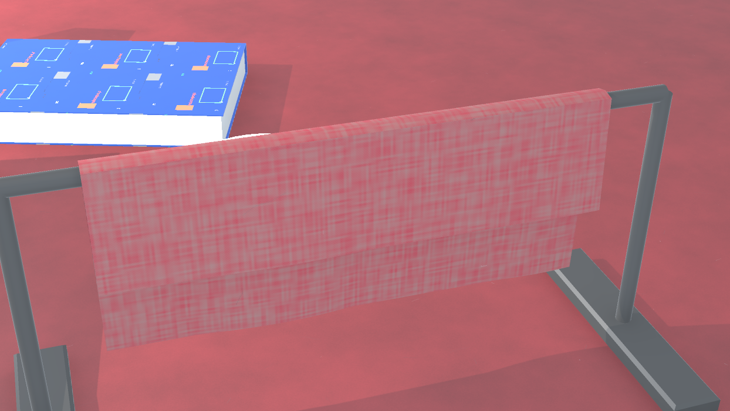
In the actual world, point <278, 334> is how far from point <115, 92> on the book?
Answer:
roughly 32.8 cm
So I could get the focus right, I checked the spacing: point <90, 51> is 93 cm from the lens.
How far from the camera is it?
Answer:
93 cm
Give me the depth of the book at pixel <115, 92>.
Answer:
roughly 85.6 cm
